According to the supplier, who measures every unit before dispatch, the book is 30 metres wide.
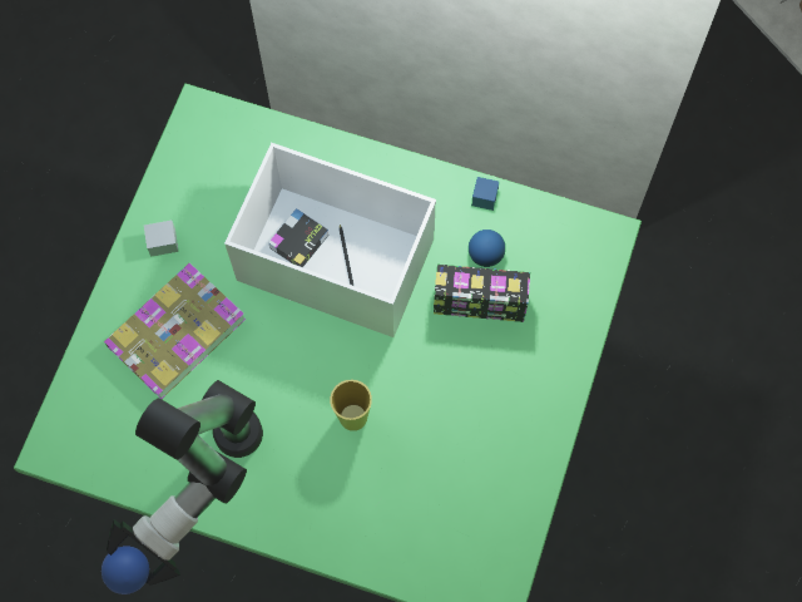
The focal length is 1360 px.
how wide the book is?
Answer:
That 30 metres doesn't fit this picture. I'd estimate 0.14 metres.
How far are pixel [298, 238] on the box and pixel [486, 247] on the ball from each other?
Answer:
Roughly 0.33 metres in a straight line.
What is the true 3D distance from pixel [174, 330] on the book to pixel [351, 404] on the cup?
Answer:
approx 0.33 metres
